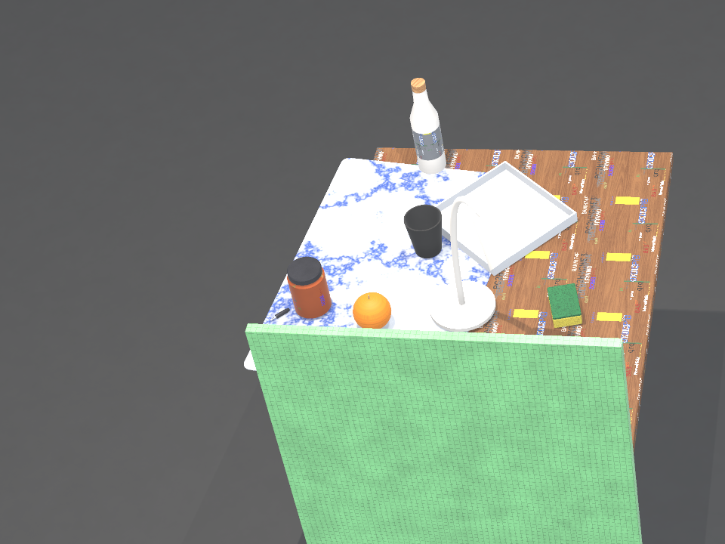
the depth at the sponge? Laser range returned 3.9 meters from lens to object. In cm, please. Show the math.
Depth ~ 390.0 cm (from the question)
No estimate is needed, so the answer is 390.0 cm.
